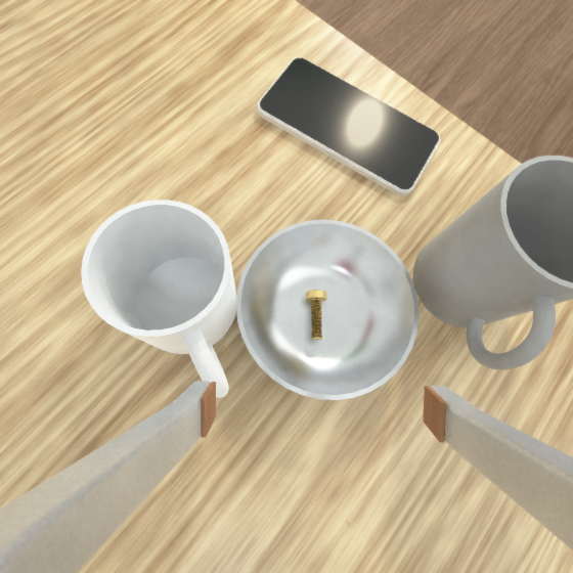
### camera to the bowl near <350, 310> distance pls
The camera is 10.8in from the bowl near <350, 310>.

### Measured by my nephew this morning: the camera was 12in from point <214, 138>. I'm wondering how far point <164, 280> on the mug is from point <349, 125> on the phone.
It comes to 7.9in.

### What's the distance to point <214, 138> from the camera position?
The stated value is 12in.

